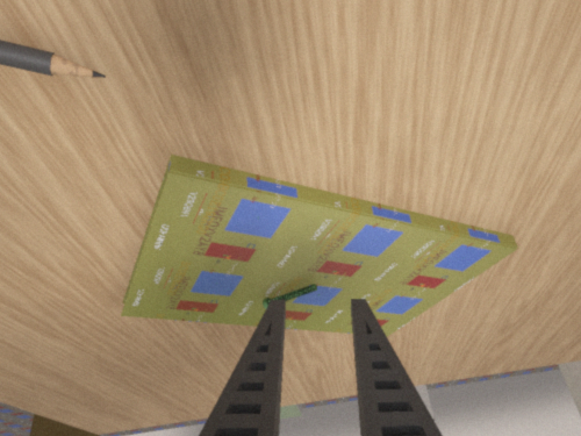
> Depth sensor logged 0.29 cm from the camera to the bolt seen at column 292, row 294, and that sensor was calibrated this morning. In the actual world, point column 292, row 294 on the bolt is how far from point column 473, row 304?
0.175 metres
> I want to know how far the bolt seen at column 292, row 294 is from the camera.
I think there's been a mix-up: it looks like 0.287 metres, not 0.29 cm.
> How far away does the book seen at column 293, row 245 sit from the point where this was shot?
Roughly 0.248 metres from the viewpoint.
